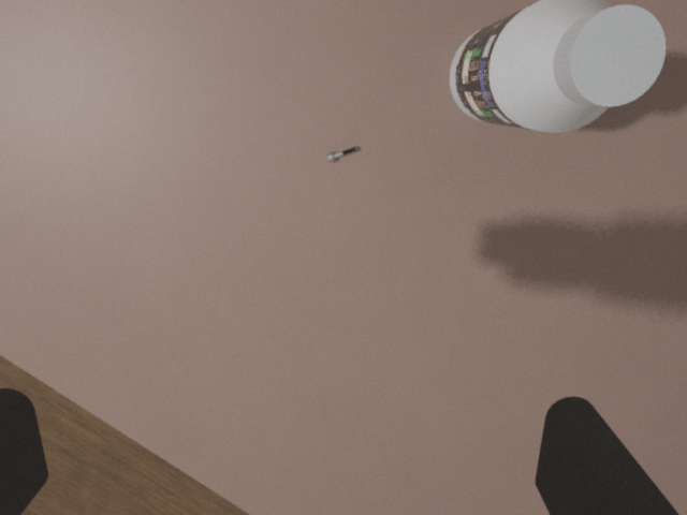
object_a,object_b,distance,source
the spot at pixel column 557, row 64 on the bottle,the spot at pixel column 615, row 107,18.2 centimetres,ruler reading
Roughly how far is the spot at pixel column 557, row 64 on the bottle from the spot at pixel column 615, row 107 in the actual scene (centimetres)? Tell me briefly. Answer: Using the given value, 18.2 centimetres.
